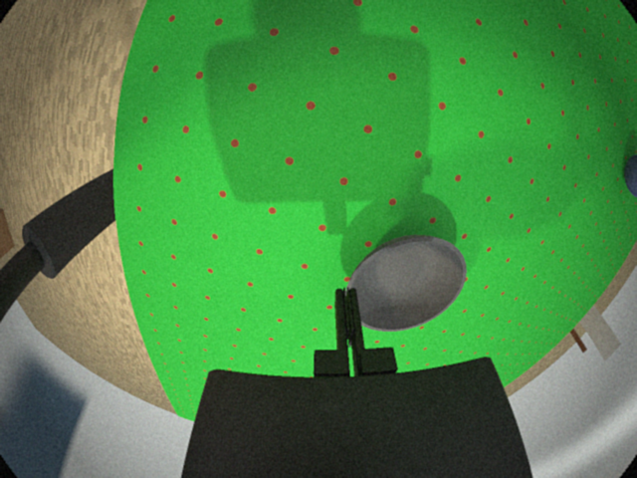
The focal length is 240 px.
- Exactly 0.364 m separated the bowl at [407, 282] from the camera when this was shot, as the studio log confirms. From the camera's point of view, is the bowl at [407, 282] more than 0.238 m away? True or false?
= True.
